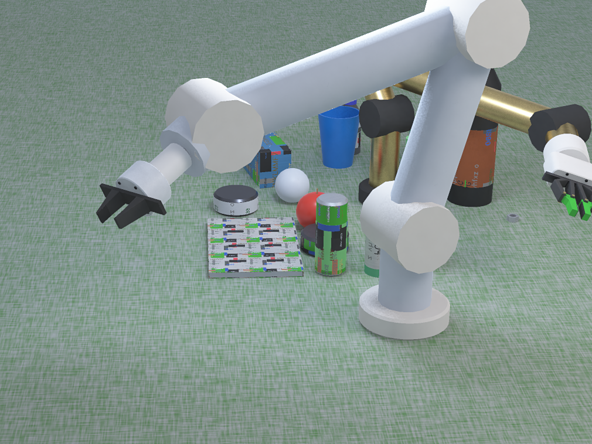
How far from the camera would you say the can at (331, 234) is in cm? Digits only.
203
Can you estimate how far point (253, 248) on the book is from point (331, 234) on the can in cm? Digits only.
17
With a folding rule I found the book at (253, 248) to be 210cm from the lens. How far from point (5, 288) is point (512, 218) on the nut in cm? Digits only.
92
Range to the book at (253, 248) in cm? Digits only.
210
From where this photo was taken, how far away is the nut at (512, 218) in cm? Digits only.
225
